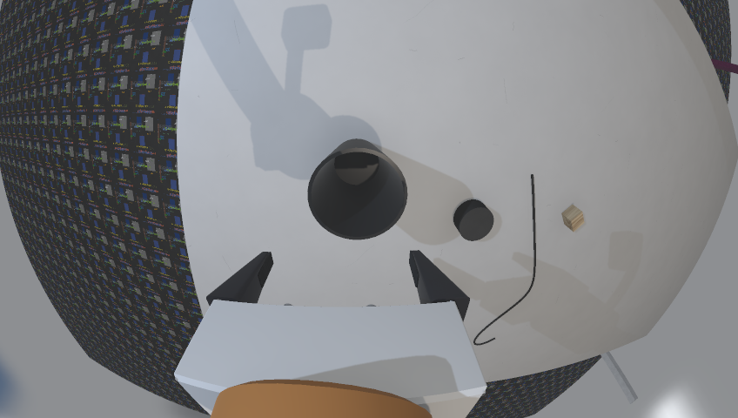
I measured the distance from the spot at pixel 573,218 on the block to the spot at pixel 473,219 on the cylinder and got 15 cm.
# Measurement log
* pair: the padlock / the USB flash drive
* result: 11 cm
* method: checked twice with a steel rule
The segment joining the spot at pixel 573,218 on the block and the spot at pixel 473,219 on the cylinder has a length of 15 cm.
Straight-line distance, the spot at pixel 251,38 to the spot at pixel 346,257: 24 cm.
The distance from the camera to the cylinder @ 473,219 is 26 cm.
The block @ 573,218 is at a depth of 27 cm.
